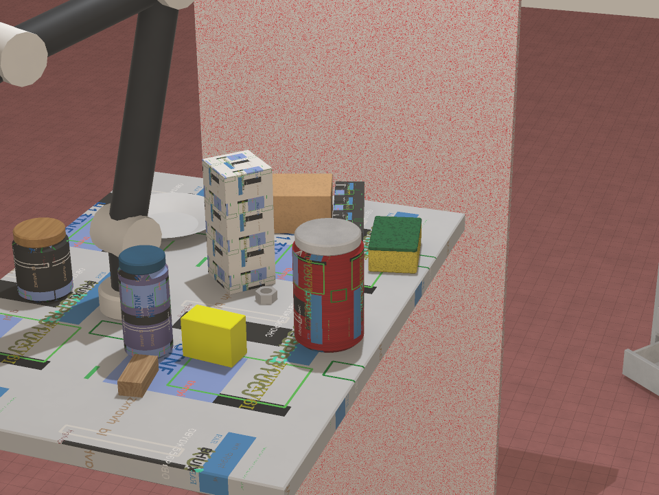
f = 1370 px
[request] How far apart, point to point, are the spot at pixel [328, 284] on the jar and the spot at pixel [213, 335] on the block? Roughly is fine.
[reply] 15 cm
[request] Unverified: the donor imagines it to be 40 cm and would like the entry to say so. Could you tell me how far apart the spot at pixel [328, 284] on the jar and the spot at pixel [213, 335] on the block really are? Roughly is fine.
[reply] 15 cm
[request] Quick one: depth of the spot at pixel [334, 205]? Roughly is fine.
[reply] 203 cm
